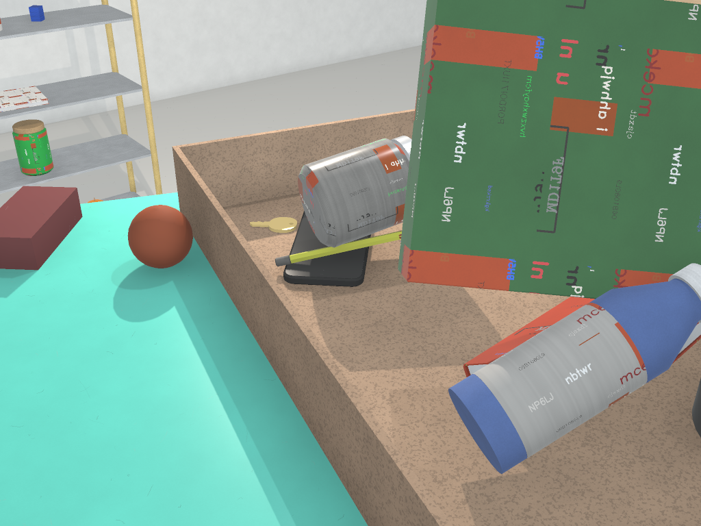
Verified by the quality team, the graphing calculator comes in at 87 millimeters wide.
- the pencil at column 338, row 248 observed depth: 693 millimeters.
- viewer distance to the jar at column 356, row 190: 664 millimeters.
